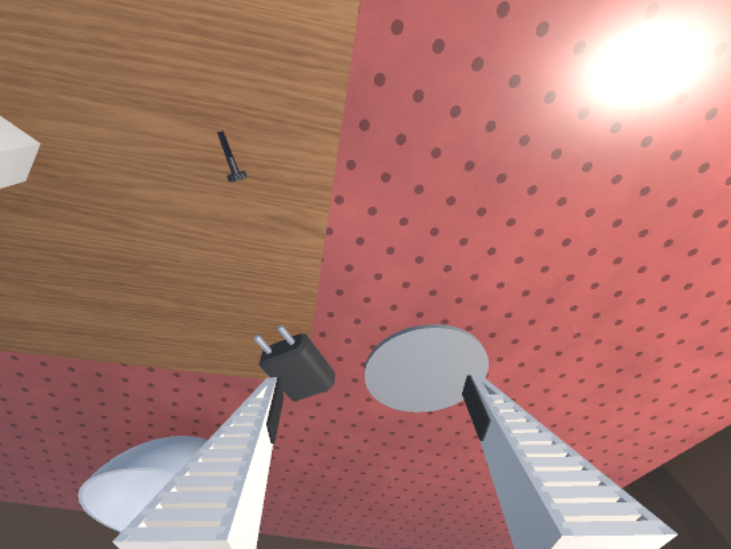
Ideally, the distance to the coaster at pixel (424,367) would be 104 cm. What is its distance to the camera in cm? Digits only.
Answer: 24
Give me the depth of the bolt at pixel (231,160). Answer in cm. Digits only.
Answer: 15
